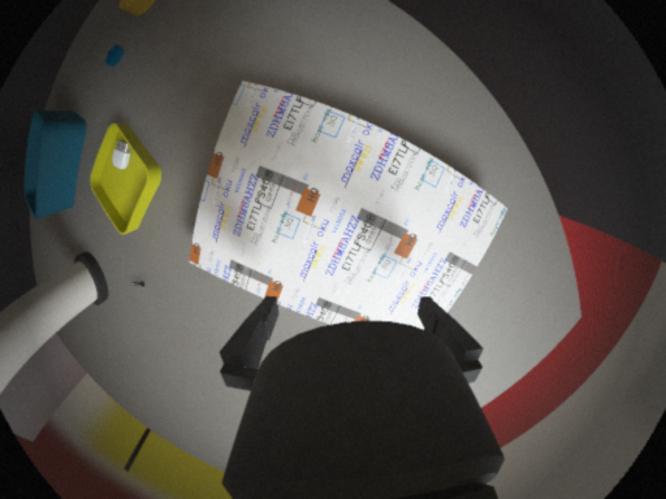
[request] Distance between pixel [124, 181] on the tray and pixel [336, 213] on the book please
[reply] about 0.246 m
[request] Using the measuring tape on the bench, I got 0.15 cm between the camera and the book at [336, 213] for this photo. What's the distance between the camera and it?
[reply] I think there's been a mix-up: it looks like 0.155 m, not 0.15 cm.
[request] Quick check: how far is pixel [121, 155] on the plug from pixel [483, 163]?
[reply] about 0.36 m
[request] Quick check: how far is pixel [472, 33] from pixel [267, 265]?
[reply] about 0.484 m
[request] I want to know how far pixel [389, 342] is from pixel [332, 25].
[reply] about 0.228 m
